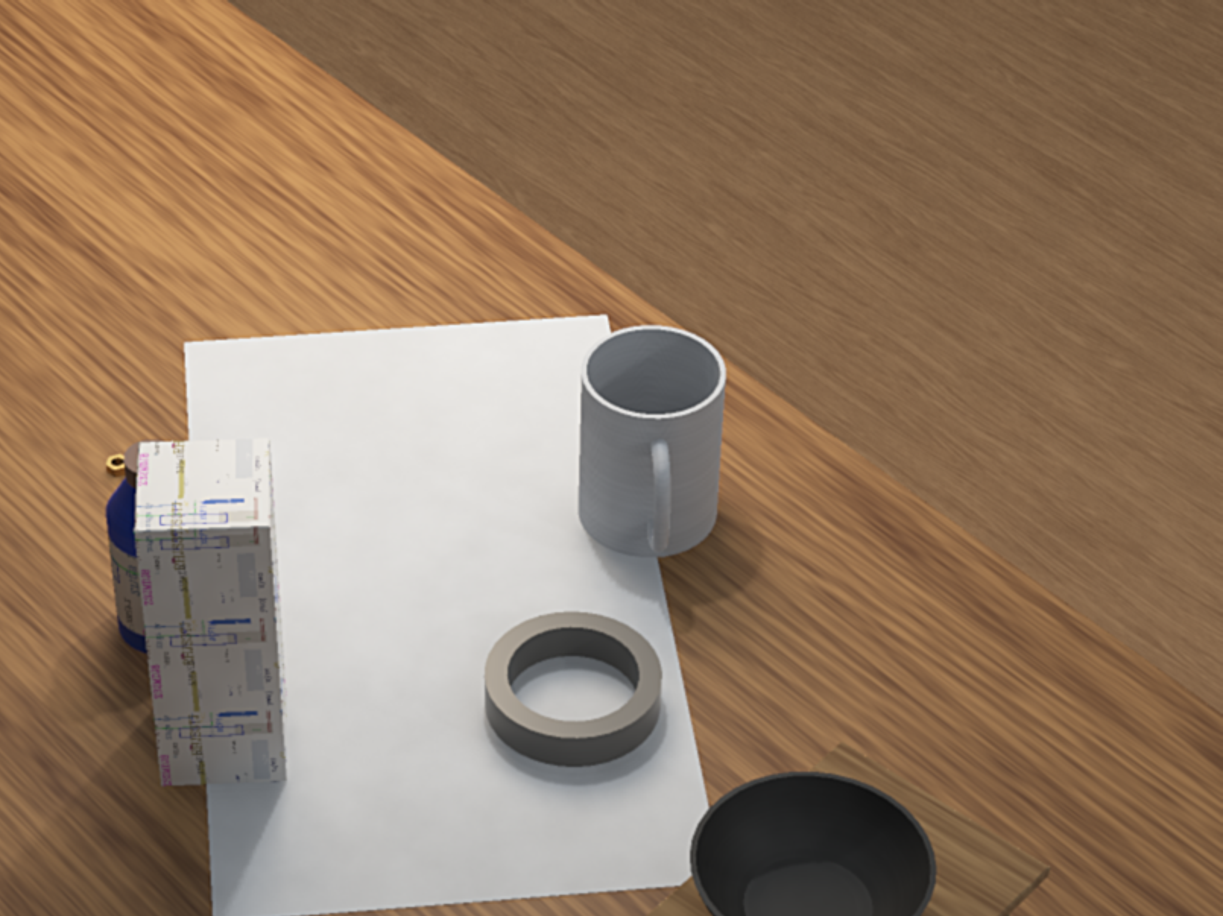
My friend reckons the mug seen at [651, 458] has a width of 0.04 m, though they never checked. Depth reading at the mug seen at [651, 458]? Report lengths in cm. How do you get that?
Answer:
Real size ≈ 8.4 cm
Edges: (579, 439), (720, 443)
Size in pixels = √((720 − 579)² + (443 − 439)²) = 141 px
Focal length ≈ 3150 px
Depth = focal length × real size / size in pixels = 3150 × 8.4 / 141 = 187.7 cm
